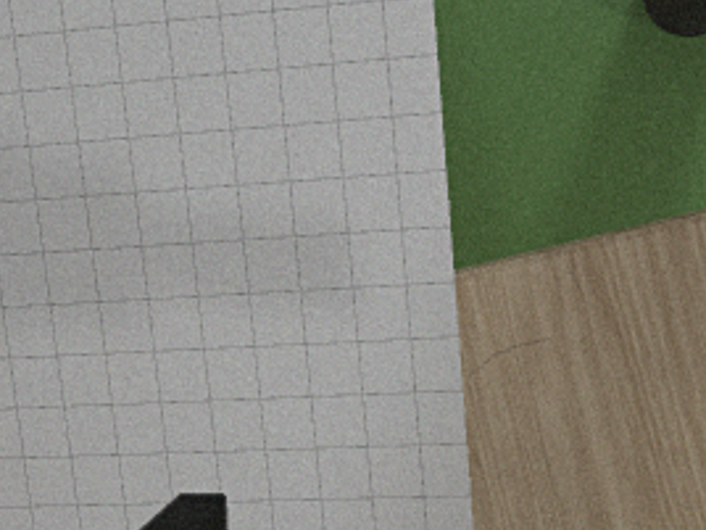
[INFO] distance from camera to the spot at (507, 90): 865 millimeters.
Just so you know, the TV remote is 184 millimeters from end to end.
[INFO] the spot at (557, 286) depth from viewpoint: 239 millimeters.
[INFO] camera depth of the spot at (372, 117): 249 millimeters.
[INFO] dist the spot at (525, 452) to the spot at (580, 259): 57 millimeters.
